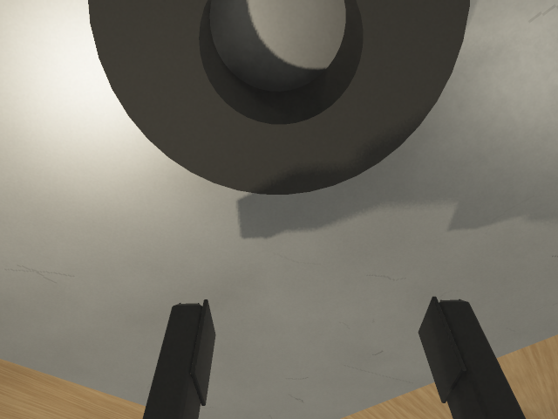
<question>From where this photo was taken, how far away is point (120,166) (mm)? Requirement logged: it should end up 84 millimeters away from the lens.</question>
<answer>About 109 millimeters.</answer>
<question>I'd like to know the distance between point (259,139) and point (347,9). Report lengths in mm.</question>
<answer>Just about 35 millimeters.</answer>
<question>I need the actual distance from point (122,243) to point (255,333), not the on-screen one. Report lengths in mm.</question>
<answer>Straight line: 75 millimeters.</answer>
